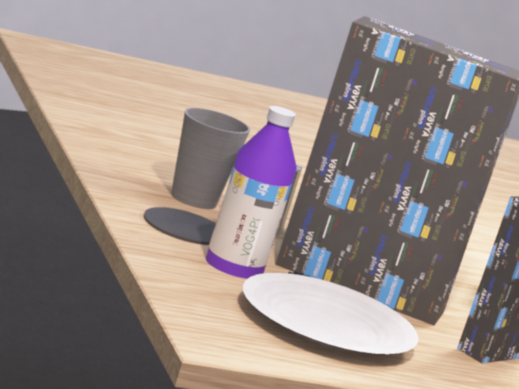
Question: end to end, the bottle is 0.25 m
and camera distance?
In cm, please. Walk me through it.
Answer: Actual size = 25.0 cm (your figure)
Edge pixels: (231, 275), (283, 108)
Size in pixels = √((283 - 231)² + (275 - 108)²) = 175 px
Focal length ≈ 1910 px
Depth = focal length · actual size / size in pixels = 1910 · 25.0 / 175 = 272.9 cm
